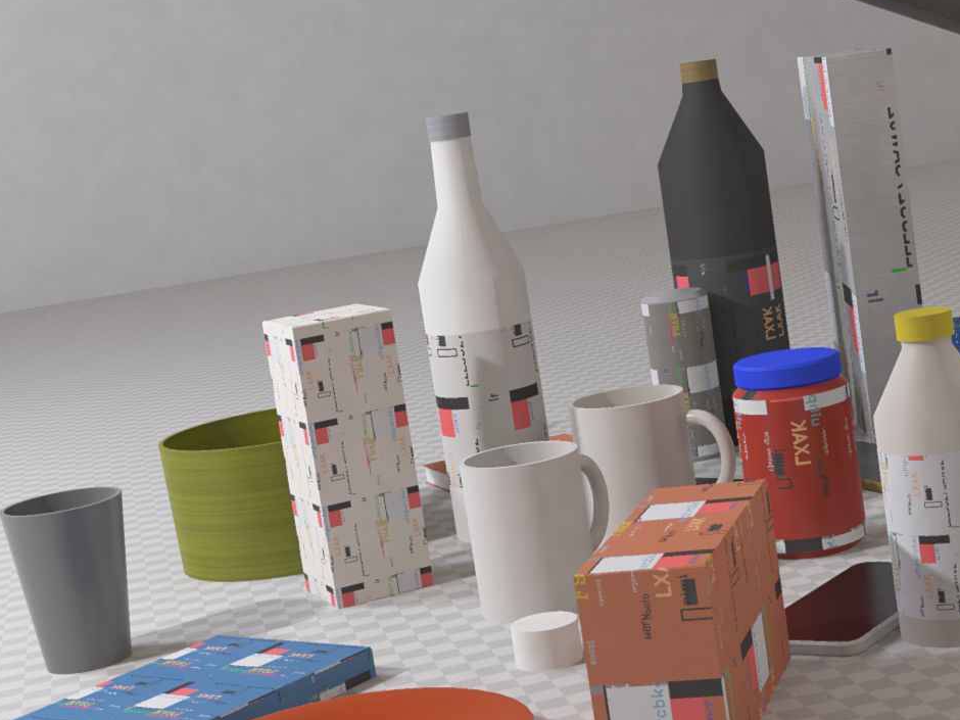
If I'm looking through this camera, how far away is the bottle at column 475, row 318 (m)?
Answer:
~1.45 m.
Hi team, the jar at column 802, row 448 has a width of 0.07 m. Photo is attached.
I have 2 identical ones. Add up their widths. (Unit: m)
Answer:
0.14 m.
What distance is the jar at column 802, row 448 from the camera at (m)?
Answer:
~1.26 m.
